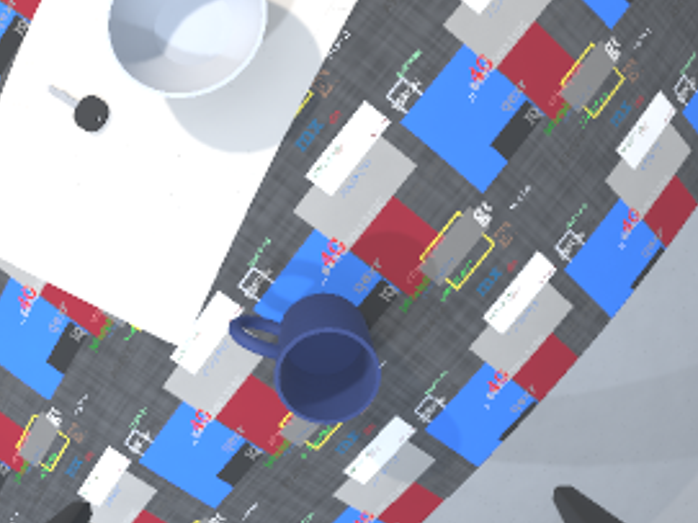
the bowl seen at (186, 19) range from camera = 36 cm.
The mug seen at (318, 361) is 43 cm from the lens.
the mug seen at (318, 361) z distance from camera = 43 cm.
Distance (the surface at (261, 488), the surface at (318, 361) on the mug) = 13.5 cm.
